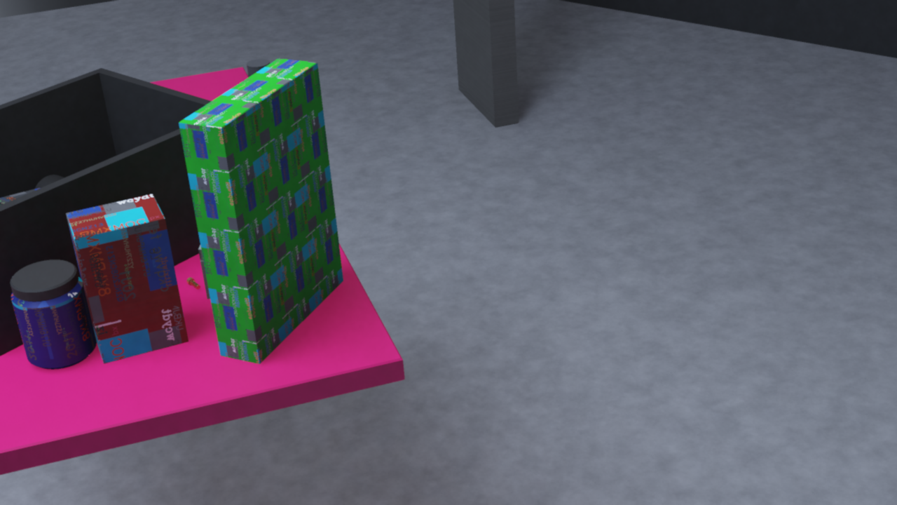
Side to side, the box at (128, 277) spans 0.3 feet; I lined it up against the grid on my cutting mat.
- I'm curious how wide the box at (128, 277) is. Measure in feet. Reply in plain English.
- Edge to edge, the box at (128, 277) spans 0.3 feet.
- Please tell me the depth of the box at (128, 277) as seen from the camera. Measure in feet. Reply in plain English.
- The depth of the box at (128, 277) is 4.1 feet.
